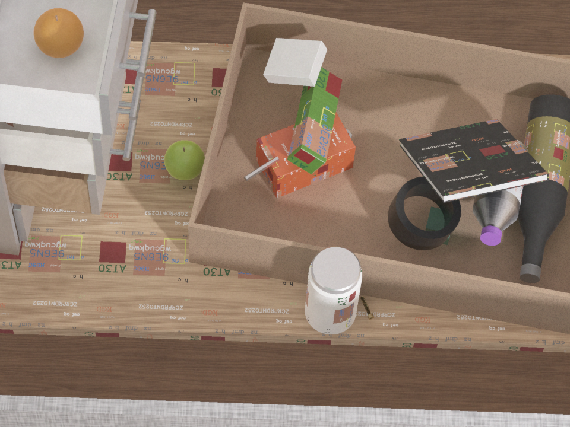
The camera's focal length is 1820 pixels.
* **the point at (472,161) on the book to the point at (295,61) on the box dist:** 0.3 m
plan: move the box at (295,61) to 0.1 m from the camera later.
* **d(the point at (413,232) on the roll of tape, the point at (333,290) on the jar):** 0.2 m
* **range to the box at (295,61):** 2.8 m
